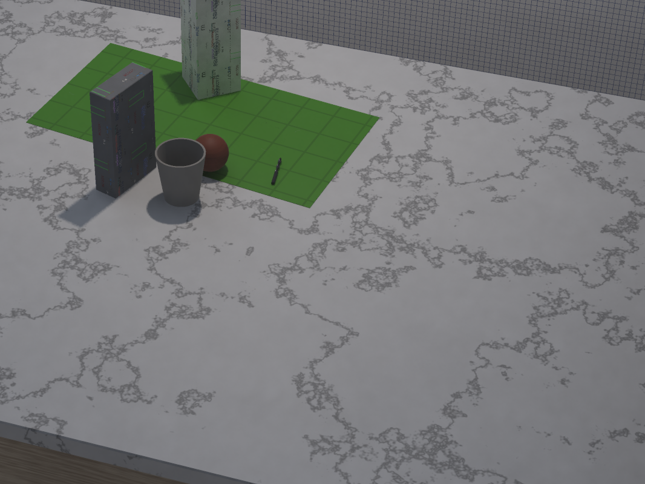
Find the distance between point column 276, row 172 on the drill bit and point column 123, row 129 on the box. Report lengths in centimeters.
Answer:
Somewhere around 25 centimeters.
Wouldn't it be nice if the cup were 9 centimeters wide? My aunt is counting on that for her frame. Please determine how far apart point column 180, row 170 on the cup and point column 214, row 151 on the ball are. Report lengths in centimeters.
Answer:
Around 10 centimeters.
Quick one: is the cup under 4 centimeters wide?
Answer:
no
